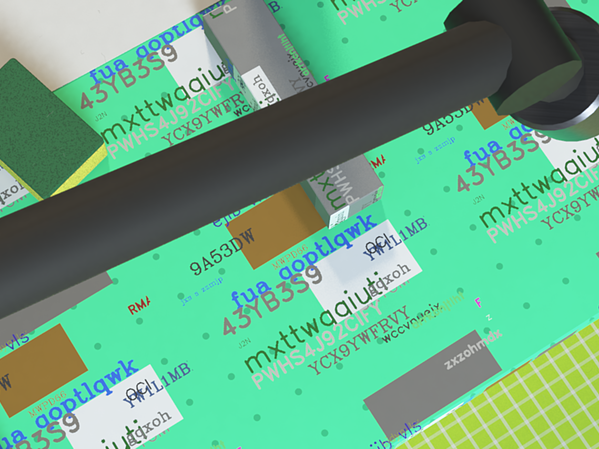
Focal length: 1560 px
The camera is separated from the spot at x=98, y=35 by 49.3 in.
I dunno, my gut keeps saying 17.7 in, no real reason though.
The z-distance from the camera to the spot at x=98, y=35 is 49.3 in.
